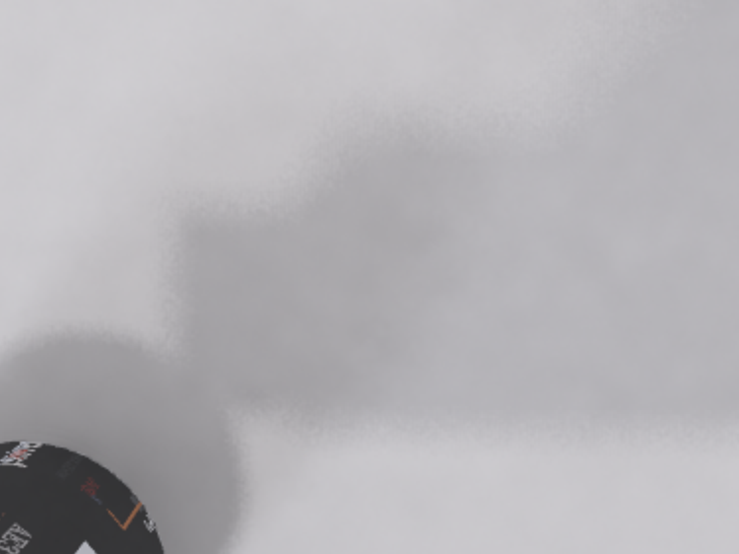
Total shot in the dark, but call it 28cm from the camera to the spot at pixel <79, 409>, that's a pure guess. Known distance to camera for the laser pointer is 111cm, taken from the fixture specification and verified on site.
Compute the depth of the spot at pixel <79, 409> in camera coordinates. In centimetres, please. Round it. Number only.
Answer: 24
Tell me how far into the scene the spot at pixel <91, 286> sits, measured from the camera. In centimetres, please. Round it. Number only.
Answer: 24
